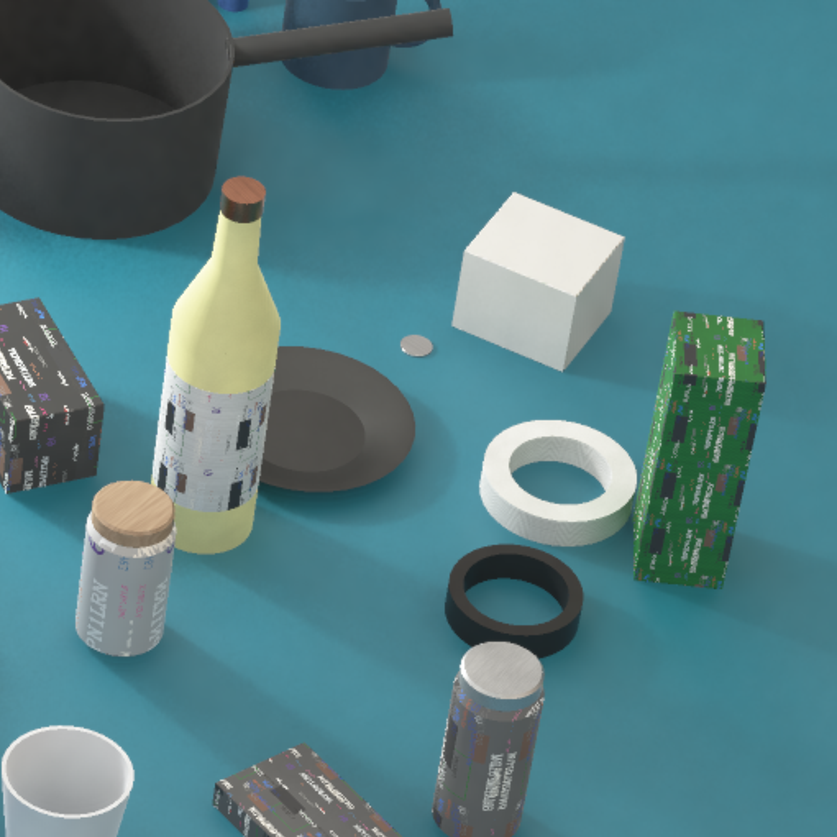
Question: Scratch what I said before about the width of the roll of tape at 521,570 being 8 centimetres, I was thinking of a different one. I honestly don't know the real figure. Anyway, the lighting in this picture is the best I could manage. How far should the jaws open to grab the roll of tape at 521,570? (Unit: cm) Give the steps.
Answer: Depth ≈ 430.7 cm
Edges: (449, 587), (580, 610)
Span in the image = √((580 − 449)² + (610 − 587)²) = 133 px
Focal length ≈ 6070 px
Physical span = depth × span in the image ÷ focal length = 430.7 × 133 ÷ 6070 = 9.4 cm
